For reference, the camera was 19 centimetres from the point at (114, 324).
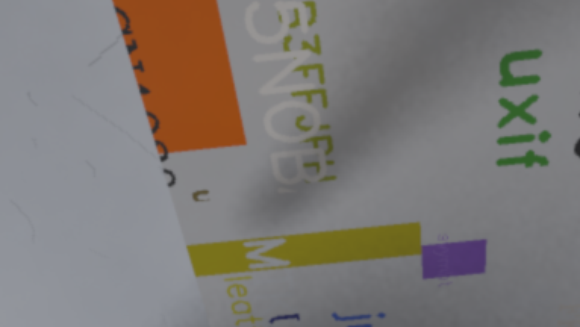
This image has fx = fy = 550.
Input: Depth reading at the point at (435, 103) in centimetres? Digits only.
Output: 12.6
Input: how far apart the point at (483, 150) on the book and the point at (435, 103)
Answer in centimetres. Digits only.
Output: 1.8
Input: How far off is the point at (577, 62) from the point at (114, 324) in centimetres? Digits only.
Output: 16.1
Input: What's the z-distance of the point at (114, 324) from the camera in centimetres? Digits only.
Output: 19
